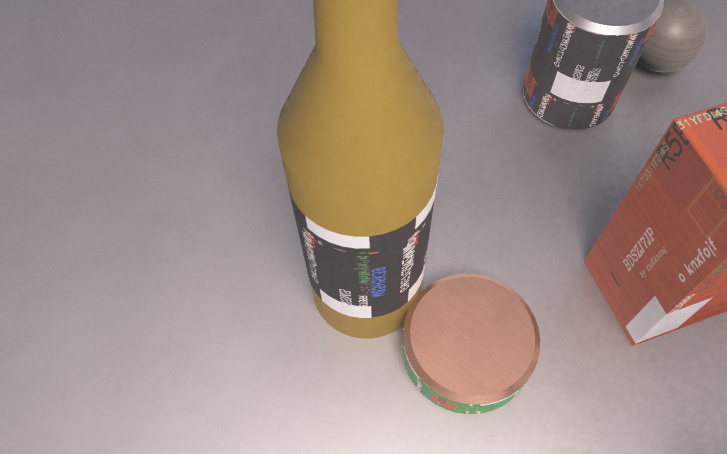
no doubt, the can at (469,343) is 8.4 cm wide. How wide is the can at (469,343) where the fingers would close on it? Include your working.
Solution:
Real size = 8.4 cm (your figure)
Answer: 8.4 cm
